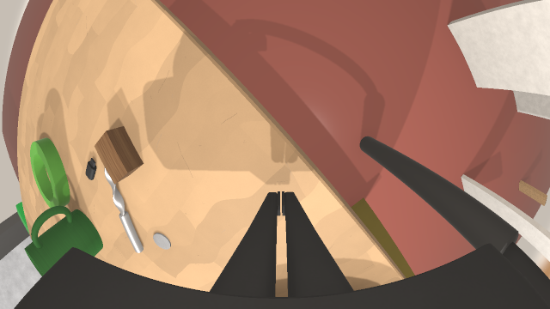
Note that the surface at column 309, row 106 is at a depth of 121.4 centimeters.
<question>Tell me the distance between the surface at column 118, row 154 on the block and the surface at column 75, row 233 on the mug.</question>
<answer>Approx. 21.7 centimeters.</answer>
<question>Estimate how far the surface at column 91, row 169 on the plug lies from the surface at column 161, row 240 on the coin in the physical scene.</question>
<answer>Approx. 13.8 centimeters.</answer>
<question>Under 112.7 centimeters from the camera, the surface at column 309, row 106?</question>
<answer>Nope.</answer>
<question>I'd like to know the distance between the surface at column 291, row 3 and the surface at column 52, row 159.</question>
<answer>Approx. 138.8 centimeters.</answer>
